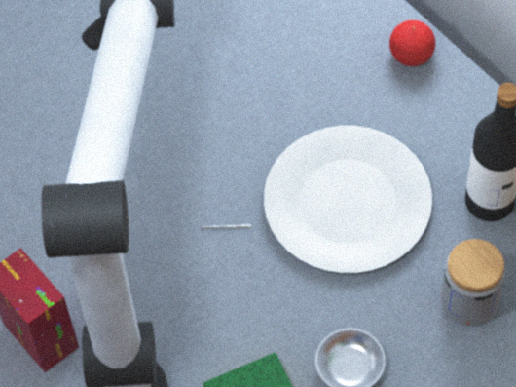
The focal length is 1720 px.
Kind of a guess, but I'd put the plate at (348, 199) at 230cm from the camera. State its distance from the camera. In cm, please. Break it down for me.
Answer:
Real size ≈ 25.2 cm
Endpoints: (264, 199), (431, 199)
Size in the image = 431 − 264 = 167 px
Distance = focal length × real size / size in the image = 1720 × 25.2 / 167 = 259.5 cm
